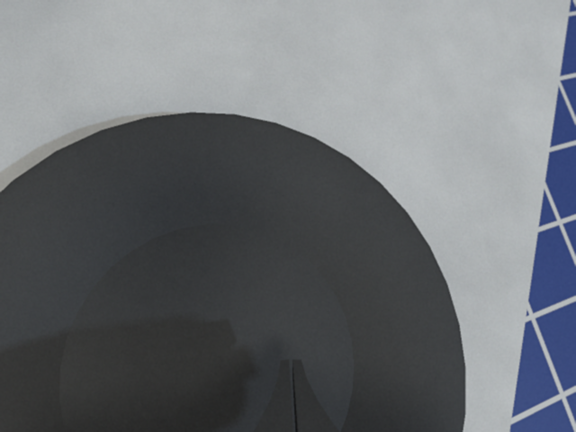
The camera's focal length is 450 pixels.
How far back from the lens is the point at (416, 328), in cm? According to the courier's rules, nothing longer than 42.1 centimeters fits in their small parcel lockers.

17.2 centimeters.

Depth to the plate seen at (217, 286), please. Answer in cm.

16.6 centimeters.

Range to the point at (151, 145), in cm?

16 centimeters.

